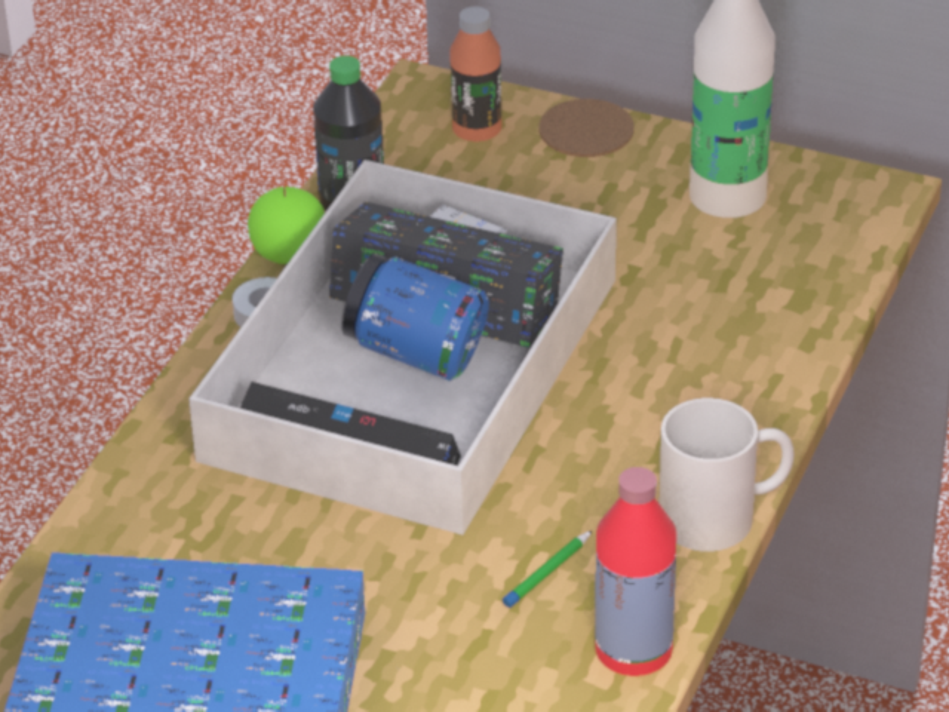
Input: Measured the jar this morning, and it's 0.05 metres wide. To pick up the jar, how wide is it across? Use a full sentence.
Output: Edge to edge, the jar spans 0.05 metres.
